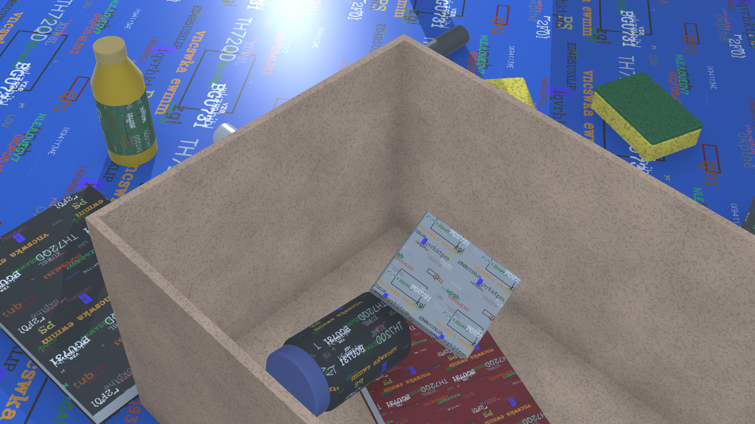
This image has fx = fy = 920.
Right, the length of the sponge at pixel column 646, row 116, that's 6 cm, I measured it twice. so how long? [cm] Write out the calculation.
Physical span = 6.0 cm (given)
So the length is 6.0 cm.
